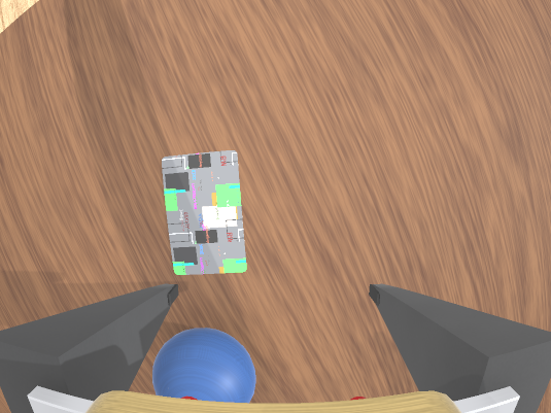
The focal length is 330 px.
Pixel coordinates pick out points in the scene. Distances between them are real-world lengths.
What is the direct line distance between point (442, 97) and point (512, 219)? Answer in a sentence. The distance is about 12.2 centimeters.
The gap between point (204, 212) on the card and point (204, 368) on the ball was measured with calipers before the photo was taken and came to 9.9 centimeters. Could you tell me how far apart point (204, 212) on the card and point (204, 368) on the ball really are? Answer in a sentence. You said it's 9.9 centimeters.
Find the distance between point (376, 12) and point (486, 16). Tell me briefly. 10.2 centimeters
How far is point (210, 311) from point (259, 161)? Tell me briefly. Straight line: 11.1 centimeters.
